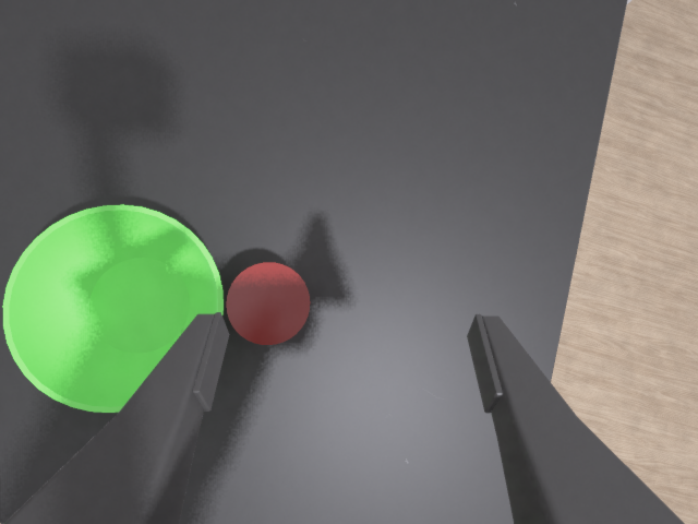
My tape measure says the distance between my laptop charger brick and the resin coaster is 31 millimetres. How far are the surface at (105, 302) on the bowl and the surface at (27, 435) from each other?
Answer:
Between the surface at (105, 302) on the bowl and the surface at (27, 435), the distance is 90 millimetres.
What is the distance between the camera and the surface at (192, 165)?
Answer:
The surface at (192, 165) is at a depth of 267 millimetres.
